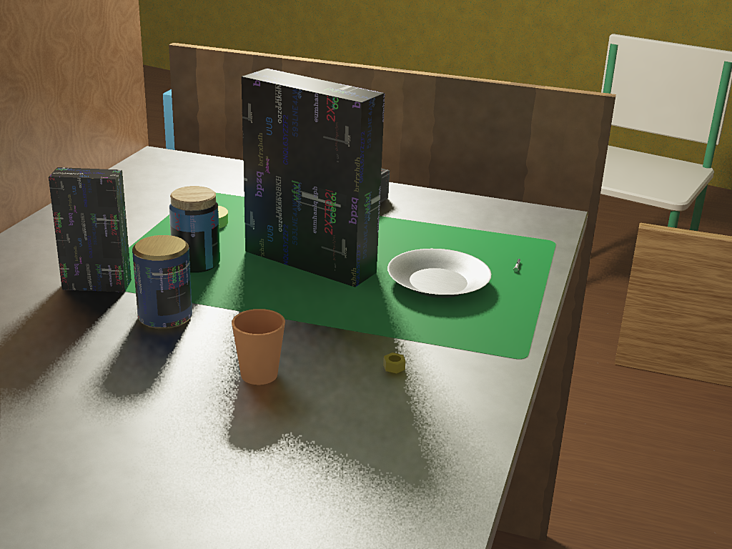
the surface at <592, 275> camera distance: 3.5 m
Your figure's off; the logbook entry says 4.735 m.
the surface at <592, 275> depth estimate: 4.735 m
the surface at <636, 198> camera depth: 4.039 m
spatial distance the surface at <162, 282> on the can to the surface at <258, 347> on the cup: 0.261 m
